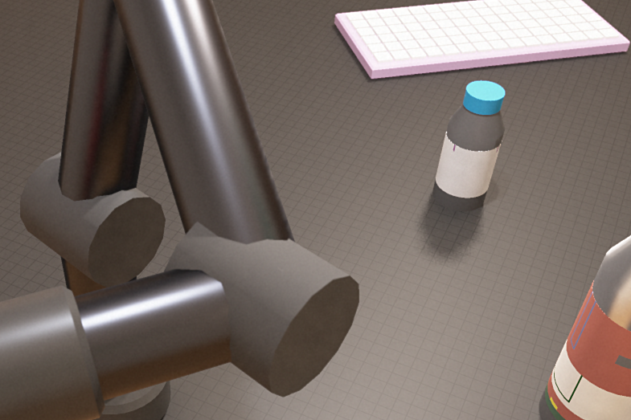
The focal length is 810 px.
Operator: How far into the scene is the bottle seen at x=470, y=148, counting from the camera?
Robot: Maybe 657 mm.
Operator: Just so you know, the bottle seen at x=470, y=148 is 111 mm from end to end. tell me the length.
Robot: From what you told me, 111 mm.
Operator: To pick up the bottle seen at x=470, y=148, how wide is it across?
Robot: 45 mm
